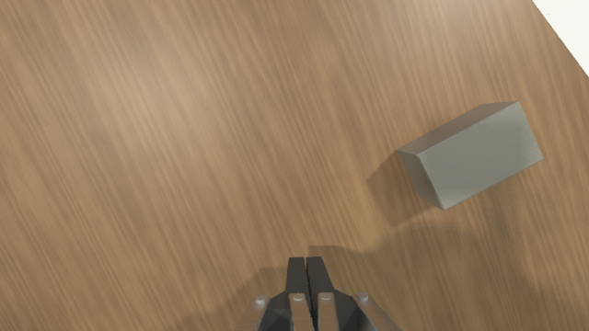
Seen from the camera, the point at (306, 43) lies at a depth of 0.18 m.
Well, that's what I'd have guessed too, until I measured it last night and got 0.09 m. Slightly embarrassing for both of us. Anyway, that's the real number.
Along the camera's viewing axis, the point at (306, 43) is 0.09 m out.
